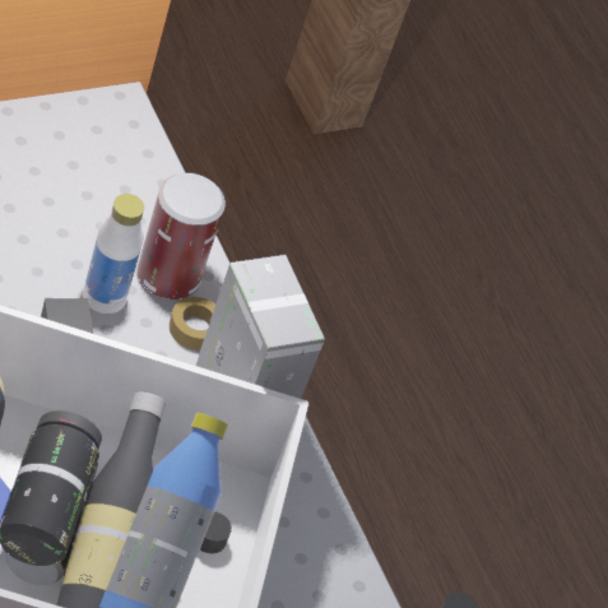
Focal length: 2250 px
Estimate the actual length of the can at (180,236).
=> About 0.4 ft.
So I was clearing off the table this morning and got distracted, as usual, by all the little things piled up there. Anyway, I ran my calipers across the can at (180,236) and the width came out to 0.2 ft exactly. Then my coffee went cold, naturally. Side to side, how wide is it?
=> 0.2 ft.
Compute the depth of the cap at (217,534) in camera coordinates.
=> About 6.6 ft.
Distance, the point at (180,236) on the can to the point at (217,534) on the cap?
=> About 1 ft.
